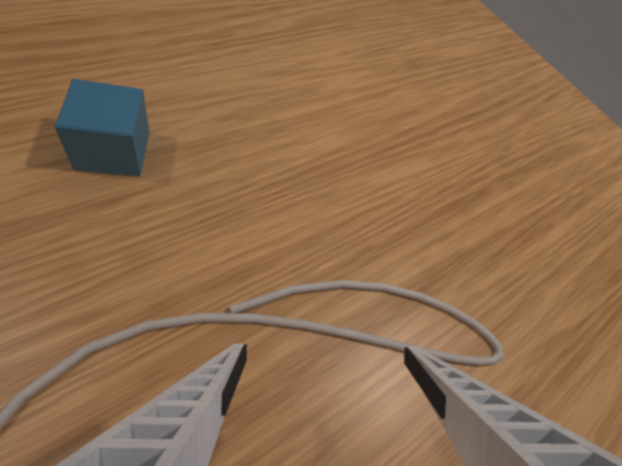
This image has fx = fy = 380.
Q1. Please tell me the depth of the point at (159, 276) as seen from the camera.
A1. Approx. 25.9 cm.

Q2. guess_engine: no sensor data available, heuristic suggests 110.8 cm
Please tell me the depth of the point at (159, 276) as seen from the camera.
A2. Approx. 25.9 cm.

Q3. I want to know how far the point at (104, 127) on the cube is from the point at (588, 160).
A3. Approx. 50.7 cm.

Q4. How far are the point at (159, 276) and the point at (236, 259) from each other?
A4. Approx. 5.3 cm.

